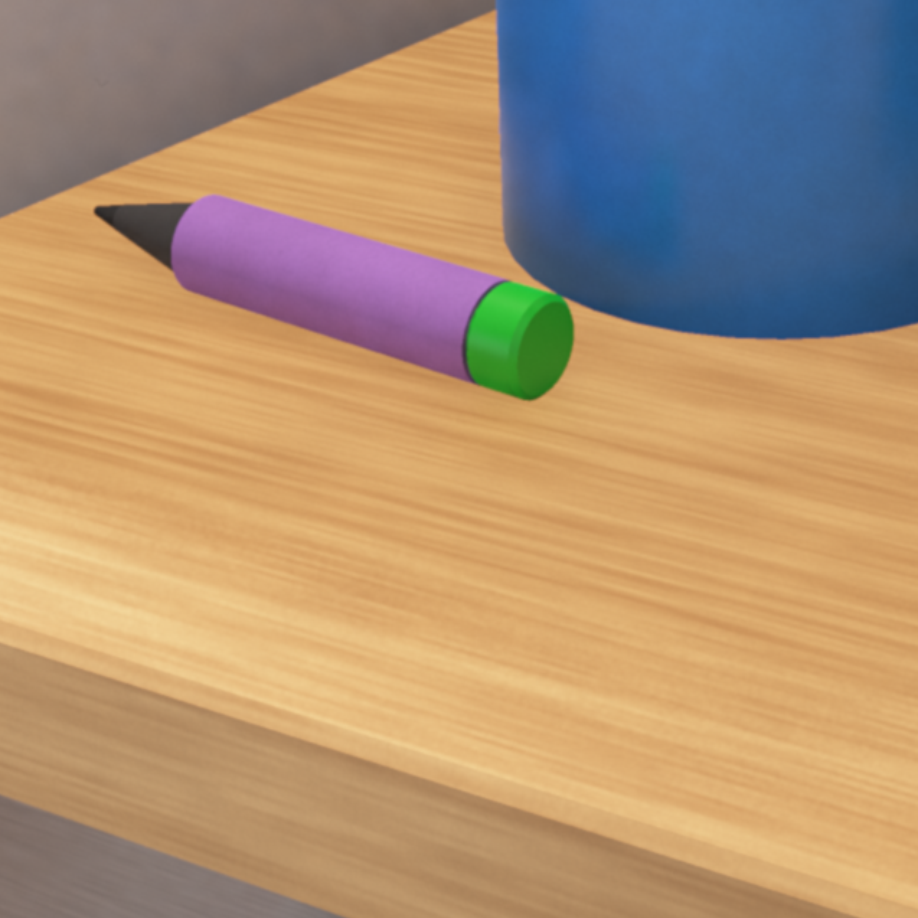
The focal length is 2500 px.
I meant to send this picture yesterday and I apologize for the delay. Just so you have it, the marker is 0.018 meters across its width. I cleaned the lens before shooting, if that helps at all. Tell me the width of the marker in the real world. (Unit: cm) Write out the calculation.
Real size = 1.8 cm (from the question)
No estimate is needed, so the answer is 1.8 cm.
